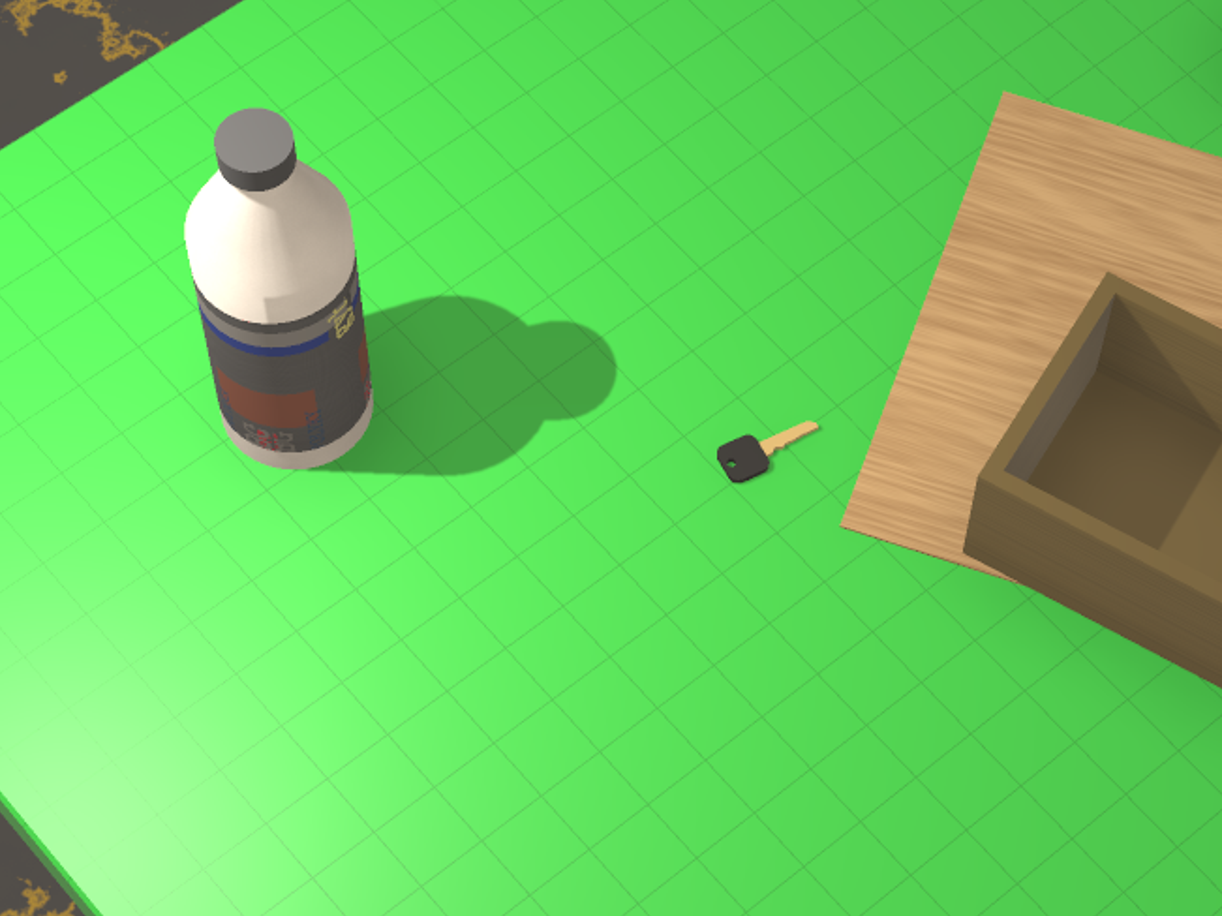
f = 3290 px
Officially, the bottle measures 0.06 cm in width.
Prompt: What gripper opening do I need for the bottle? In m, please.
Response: About 0.06 m, going by the photo. Is 0.06 cm a typo?

